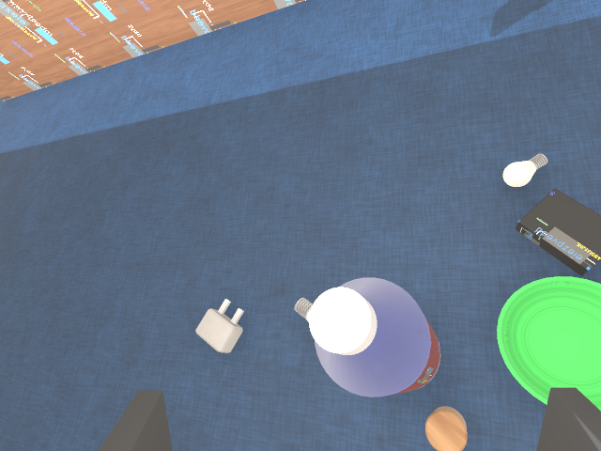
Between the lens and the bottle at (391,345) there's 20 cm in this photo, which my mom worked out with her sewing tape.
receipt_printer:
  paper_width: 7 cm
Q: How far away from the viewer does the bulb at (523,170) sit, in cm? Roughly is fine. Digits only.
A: 36
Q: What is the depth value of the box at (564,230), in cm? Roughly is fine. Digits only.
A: 32
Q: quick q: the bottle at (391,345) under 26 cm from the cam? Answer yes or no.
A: Yes.
